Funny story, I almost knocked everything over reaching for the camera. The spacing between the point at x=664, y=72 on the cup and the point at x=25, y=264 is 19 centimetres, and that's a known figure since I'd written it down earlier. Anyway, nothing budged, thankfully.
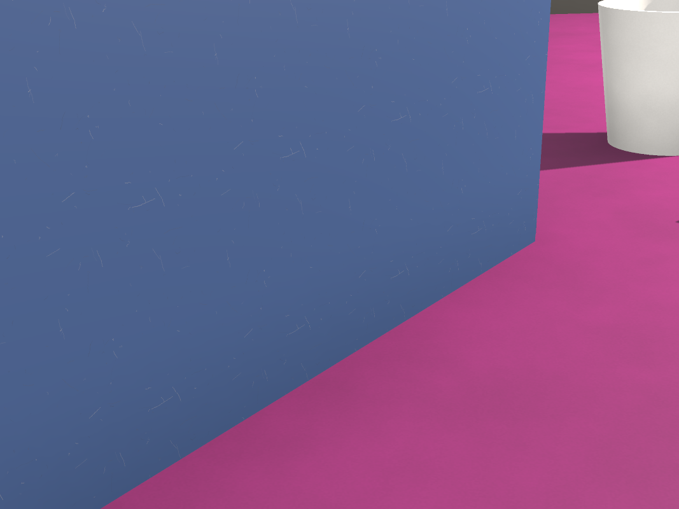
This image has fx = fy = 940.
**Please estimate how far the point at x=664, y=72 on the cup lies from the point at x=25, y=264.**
I get 19 centimetres.

